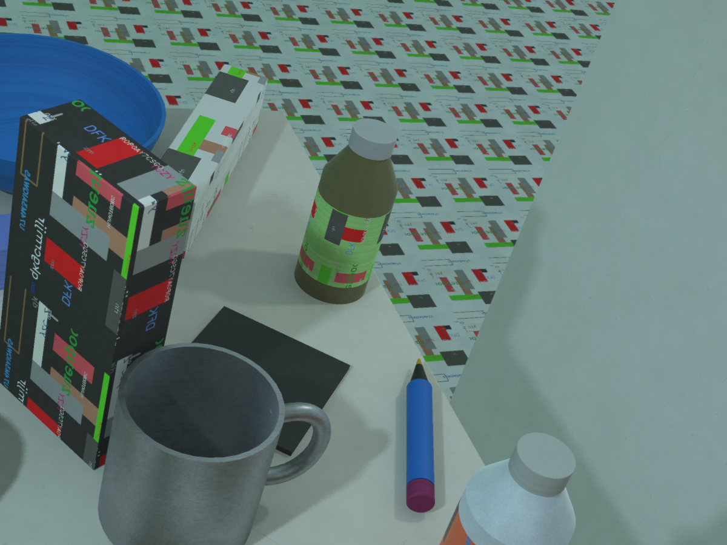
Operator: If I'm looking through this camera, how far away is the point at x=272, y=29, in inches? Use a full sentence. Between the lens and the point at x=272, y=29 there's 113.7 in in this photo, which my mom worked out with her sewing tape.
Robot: The point at x=272, y=29 has a depth from the camera of 113.7 in.
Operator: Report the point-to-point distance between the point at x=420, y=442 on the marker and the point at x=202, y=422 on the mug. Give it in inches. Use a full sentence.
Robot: From the point at x=420, y=442 on the marker to the point at x=202, y=422 on the mug it is 5.4 in.
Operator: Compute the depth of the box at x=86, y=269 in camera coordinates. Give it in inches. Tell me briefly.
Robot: The depth of the box at x=86, y=269 is 23.3 in.
